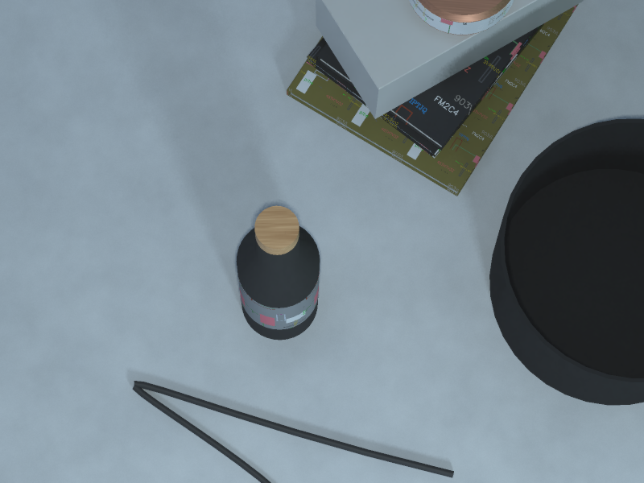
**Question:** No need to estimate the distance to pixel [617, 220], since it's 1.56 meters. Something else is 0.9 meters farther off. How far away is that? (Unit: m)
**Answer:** 2.46 meters.

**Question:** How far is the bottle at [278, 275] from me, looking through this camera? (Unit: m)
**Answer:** 1.38 meters.

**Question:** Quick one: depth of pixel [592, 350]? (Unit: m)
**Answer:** 1.53 meters.

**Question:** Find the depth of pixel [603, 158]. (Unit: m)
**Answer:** 1.55 meters.

